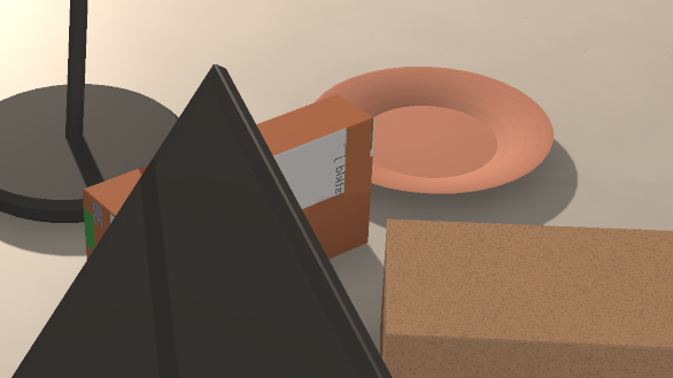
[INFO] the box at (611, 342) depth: 87.2 cm
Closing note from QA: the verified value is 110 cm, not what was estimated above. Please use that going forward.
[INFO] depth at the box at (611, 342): 110 cm
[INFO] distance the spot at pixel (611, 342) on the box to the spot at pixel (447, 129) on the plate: 42.9 cm
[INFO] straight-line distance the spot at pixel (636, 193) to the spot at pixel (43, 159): 49.1 cm
